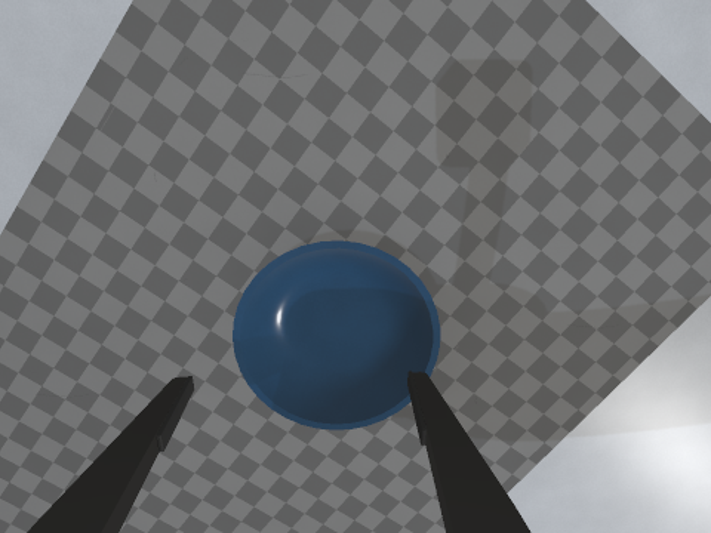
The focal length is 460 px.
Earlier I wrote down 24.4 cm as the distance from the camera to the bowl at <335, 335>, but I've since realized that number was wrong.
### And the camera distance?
about 20.3 cm

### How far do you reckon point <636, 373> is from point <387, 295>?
about 12.7 cm

